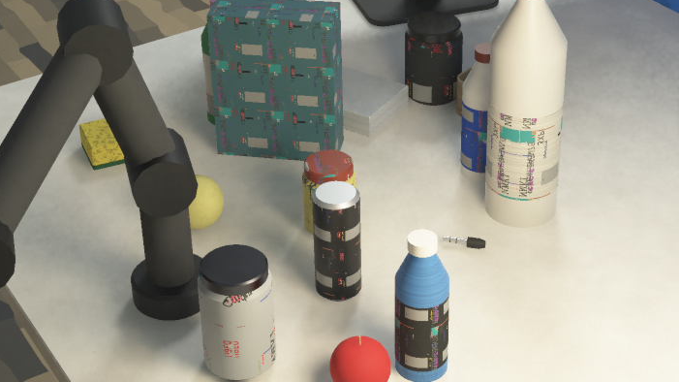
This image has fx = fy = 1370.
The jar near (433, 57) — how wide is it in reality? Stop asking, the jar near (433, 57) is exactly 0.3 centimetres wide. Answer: It looks closer to 8 centimetres, so I'd double-check that 0.3 centimetres.
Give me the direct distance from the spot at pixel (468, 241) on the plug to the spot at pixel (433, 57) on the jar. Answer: approx. 34 centimetres
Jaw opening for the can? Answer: approx. 5 centimetres
